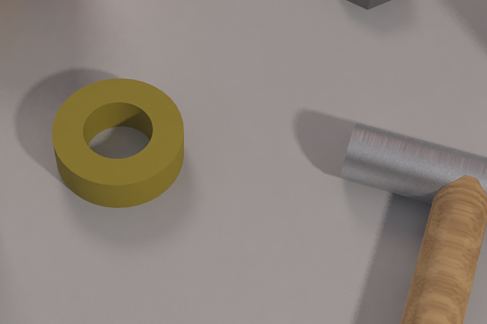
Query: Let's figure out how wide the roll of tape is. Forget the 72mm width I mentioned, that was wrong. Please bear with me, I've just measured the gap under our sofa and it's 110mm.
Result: 59mm
